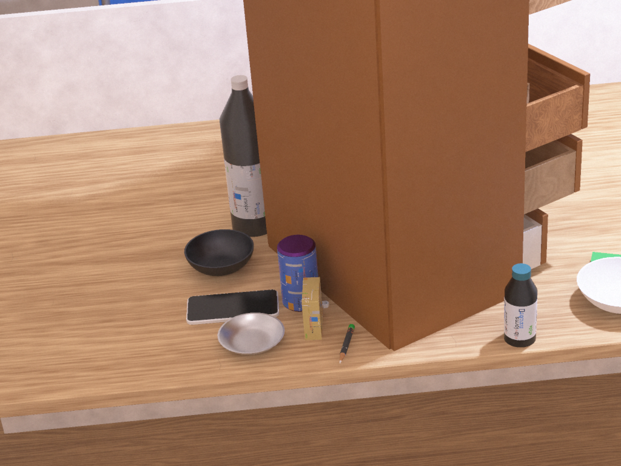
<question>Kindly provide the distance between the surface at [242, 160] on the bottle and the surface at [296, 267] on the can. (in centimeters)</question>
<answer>Around 28 centimeters.</answer>
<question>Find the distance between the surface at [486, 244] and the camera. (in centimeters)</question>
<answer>Around 213 centimeters.</answer>
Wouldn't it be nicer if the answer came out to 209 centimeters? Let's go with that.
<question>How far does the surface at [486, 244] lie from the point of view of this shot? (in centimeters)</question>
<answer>Around 213 centimeters.</answer>
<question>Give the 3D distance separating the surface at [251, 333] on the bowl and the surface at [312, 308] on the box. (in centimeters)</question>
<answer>Around 13 centimeters.</answer>
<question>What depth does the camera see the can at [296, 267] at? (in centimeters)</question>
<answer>Around 217 centimeters.</answer>
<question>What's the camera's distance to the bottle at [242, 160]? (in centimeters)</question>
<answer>Around 235 centimeters.</answer>
